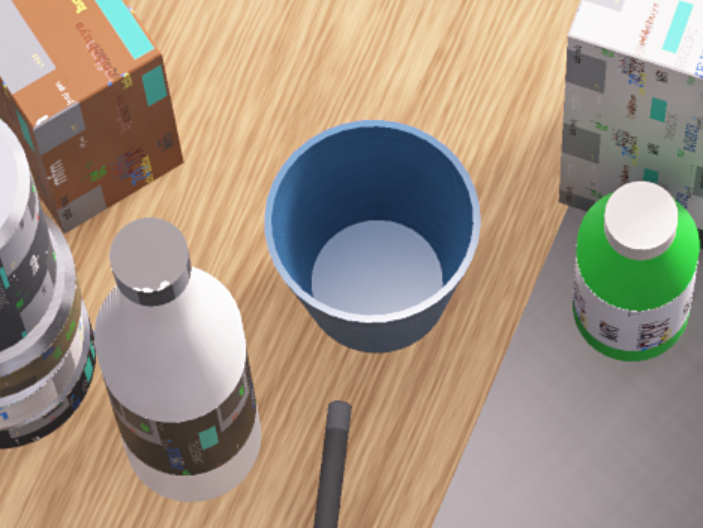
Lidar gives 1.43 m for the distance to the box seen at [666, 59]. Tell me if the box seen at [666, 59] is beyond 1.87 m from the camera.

no

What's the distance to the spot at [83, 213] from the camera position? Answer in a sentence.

That's 1.6 m.

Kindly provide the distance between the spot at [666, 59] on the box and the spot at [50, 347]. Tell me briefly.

Straight line: 0.27 m.

